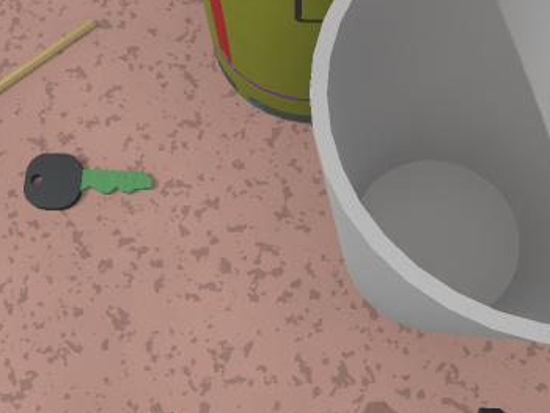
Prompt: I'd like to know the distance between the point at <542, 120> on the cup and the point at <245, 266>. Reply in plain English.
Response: It's about 10.1 cm.

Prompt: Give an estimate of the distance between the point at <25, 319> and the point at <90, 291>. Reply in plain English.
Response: My estimate is 2.3 cm.

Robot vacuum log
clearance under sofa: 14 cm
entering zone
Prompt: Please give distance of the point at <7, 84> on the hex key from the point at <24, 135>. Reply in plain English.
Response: Roughly 2.1 cm in a straight line.

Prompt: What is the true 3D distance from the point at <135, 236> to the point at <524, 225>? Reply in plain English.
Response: ~12.7 cm

